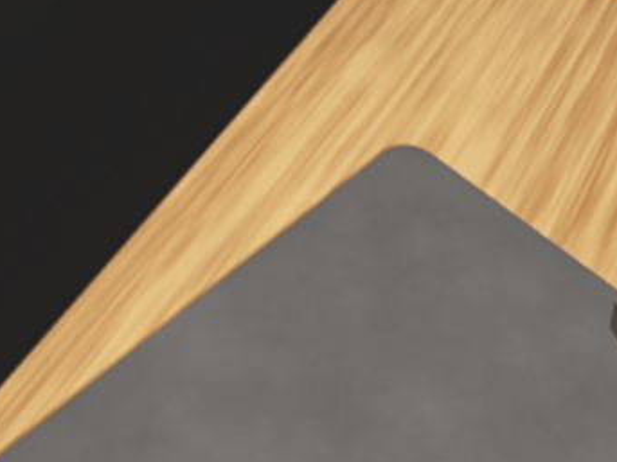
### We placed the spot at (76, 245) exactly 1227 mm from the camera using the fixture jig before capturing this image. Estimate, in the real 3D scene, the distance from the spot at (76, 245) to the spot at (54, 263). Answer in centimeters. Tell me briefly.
The distance from the spot at (76, 245) to the spot at (54, 263) is 4cm.

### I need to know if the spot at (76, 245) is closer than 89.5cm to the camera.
no

